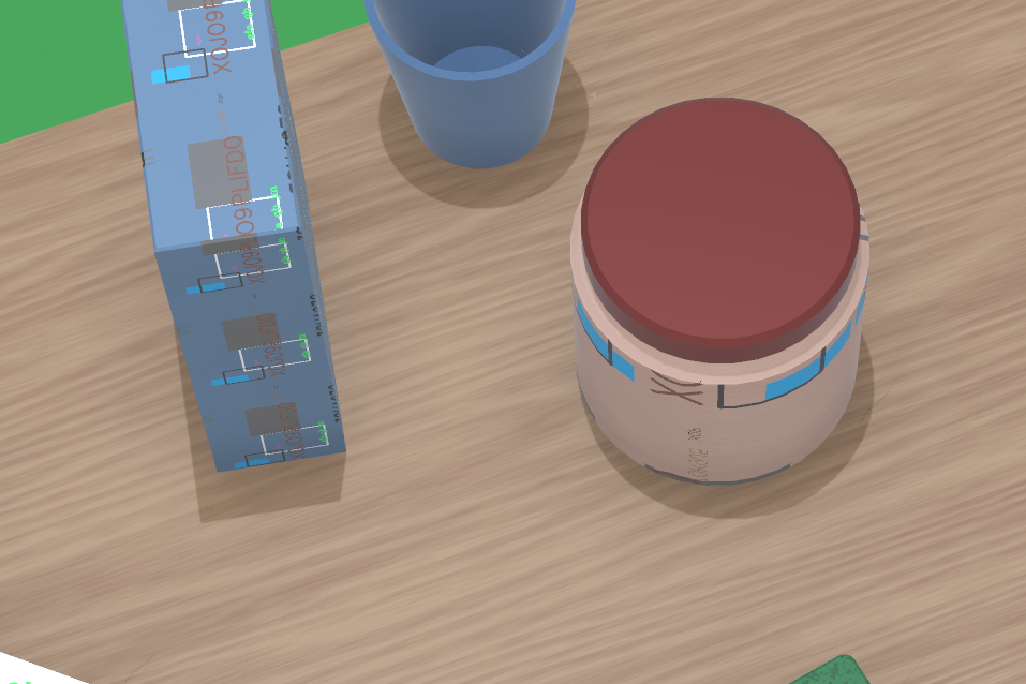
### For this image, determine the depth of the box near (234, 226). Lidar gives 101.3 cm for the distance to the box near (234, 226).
101.3 cm

